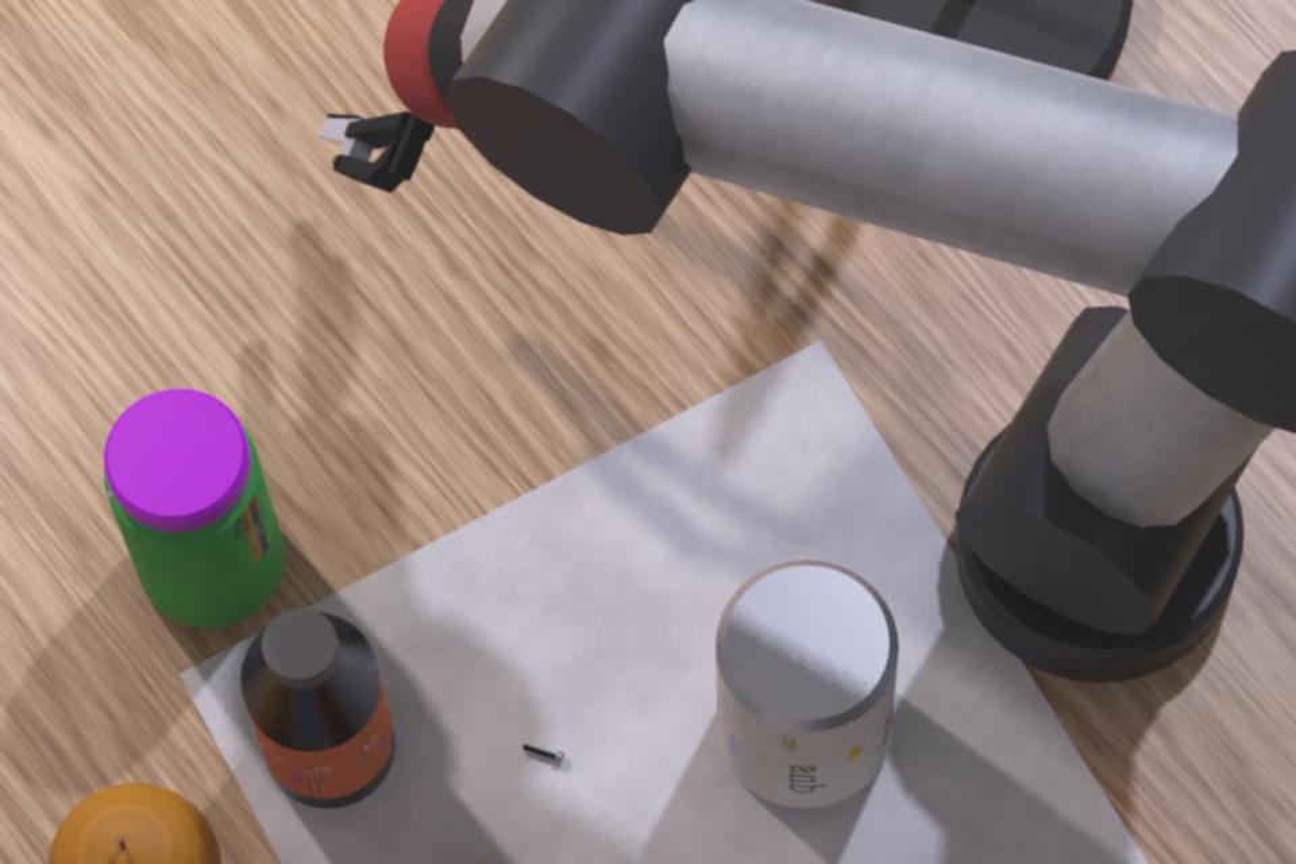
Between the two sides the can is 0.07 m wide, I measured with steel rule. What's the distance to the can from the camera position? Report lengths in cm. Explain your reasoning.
Actual size = 7.0 cm (from the question)
Opposite edges: (717, 684), (895, 684)
Size in pixels = 895 - 717 = 178 px
Focal length ≈ 4190 px
Depth = focal length * actual size / size in pixels = 4190 * 7.0 / 178 = 164.8 cm
